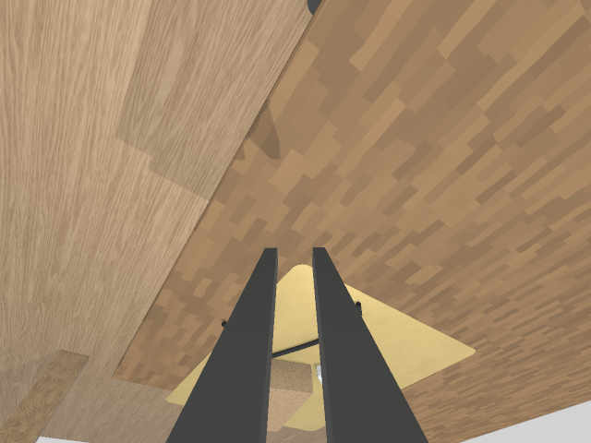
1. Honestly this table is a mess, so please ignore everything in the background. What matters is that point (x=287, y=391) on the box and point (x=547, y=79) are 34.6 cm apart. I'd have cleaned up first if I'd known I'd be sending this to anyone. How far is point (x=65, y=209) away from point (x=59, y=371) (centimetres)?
114.2 cm
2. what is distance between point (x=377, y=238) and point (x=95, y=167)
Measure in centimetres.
102.3 cm
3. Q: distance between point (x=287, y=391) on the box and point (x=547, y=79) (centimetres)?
34.6 cm
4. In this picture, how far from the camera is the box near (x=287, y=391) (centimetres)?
28.3 cm
